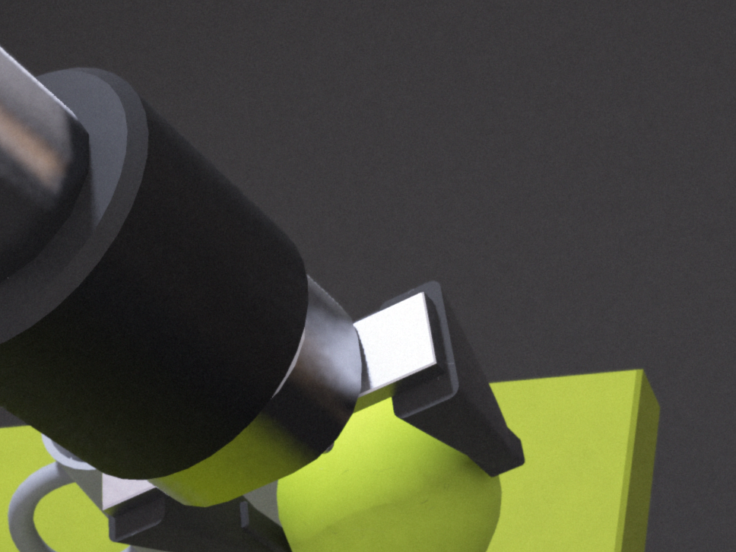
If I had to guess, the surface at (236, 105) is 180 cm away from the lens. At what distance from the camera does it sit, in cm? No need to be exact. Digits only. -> 238
